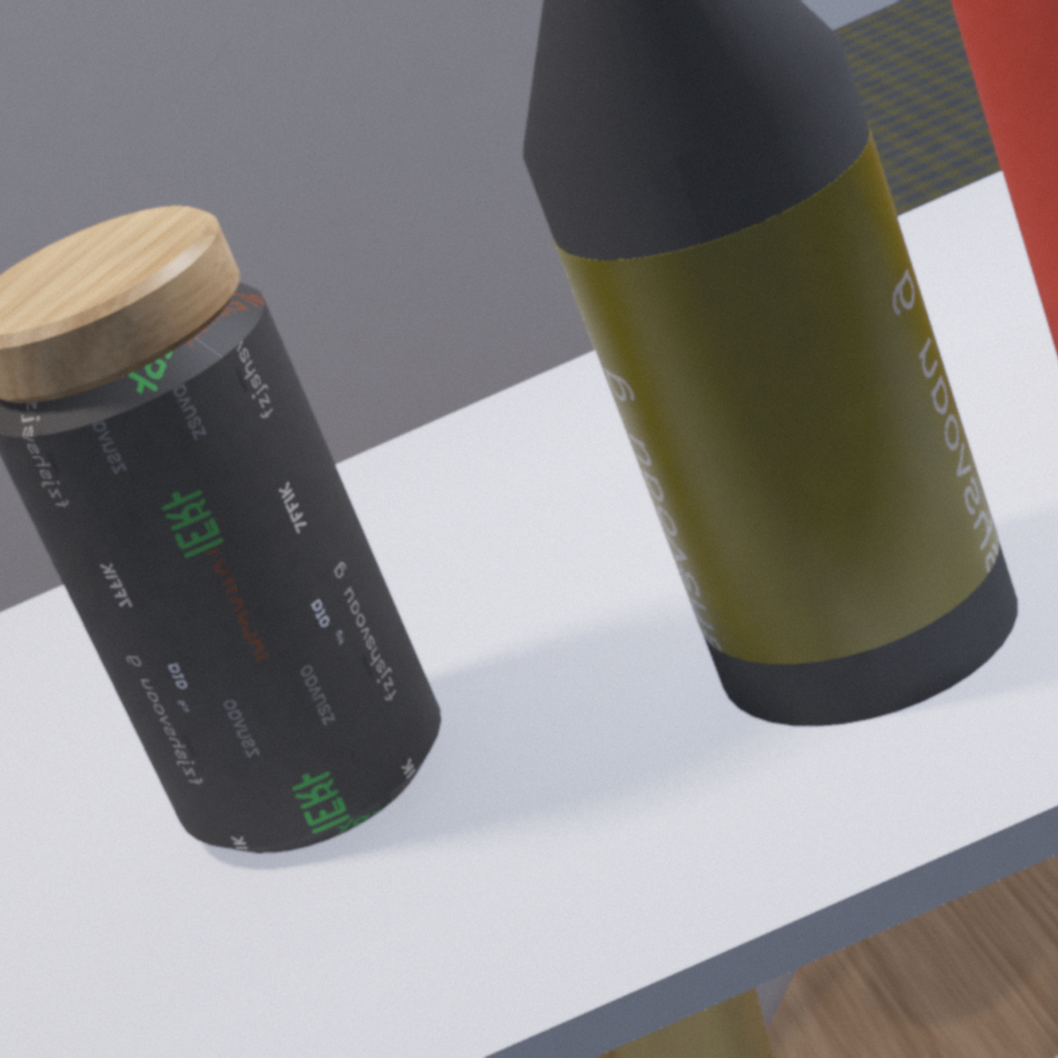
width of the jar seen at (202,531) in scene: 59 mm.
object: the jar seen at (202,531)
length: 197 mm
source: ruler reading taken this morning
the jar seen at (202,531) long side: 197 mm.
